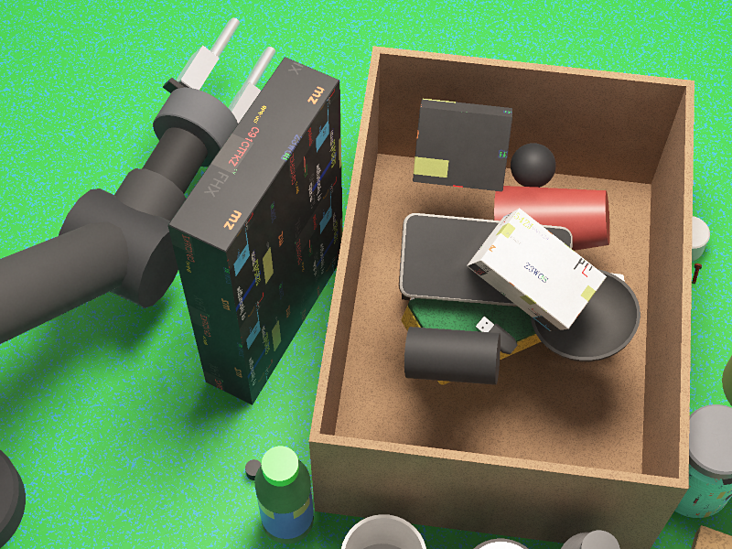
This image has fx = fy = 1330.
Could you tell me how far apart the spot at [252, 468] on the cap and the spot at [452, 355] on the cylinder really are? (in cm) 23.4 centimeters
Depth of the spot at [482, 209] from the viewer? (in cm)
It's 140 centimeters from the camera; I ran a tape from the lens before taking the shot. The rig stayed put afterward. 140 centimeters
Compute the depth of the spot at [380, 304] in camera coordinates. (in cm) 134.5 centimeters
